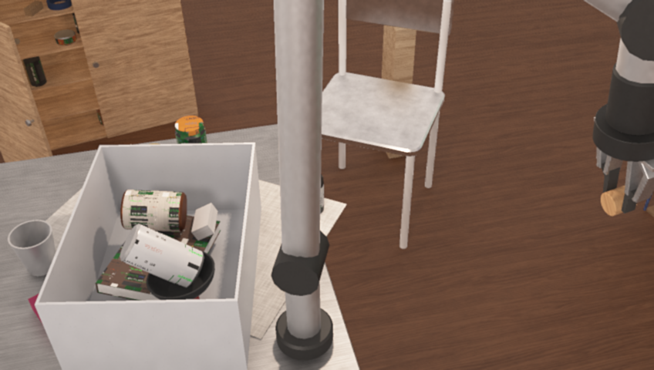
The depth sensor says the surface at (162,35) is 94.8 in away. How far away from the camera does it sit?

94.8 in

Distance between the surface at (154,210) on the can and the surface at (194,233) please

2.7 in

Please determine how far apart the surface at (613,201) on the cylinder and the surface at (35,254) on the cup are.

31.1 in

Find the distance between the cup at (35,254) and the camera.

39.9 in

